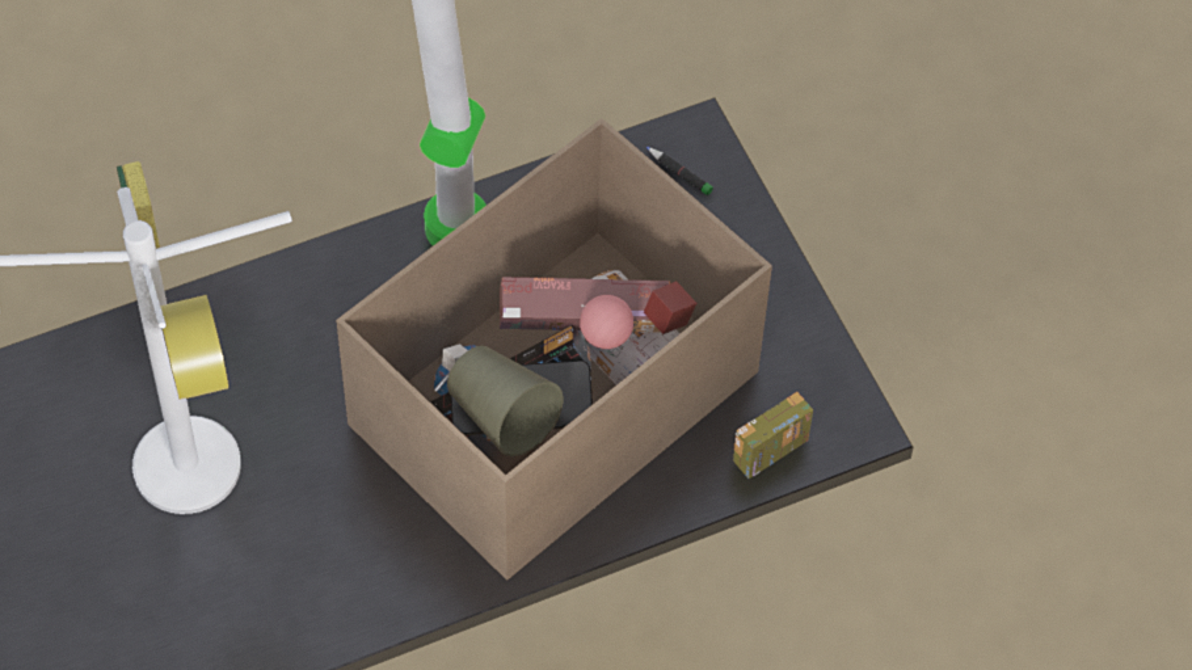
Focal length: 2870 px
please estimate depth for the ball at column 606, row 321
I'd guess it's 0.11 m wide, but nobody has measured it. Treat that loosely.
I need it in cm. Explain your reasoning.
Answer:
Real size ≈ 5.5 cm
Endpoints: (580, 321), (632, 321)
Apparent size = 632 − 580 = 52 px
Depth = focal length × real size / apparent size = 2870 × 5.5 / 52 = 303.6 cm
